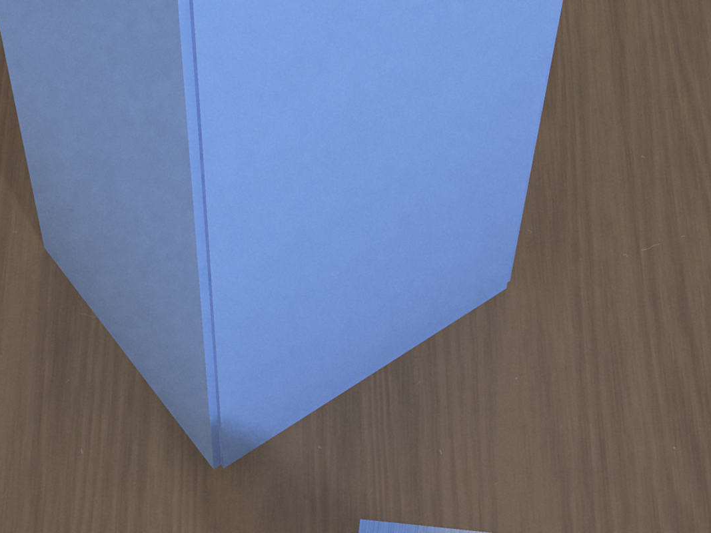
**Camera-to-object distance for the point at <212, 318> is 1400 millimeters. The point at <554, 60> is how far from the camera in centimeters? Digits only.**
184.6

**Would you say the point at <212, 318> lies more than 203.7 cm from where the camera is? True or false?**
False.

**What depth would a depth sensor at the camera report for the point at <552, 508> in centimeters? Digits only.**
159.9

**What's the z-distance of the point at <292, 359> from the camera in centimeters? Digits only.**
153.5

